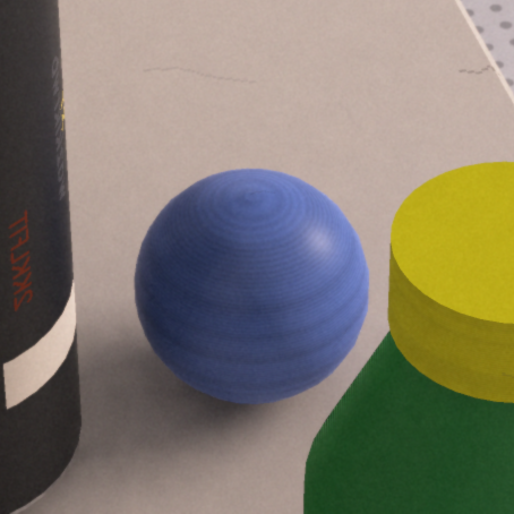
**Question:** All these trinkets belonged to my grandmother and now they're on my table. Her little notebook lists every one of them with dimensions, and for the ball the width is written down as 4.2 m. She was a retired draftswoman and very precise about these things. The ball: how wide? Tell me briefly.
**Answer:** Roughly 4.2 centimetres. The 4.2 m figure must have the wrong number or unit.

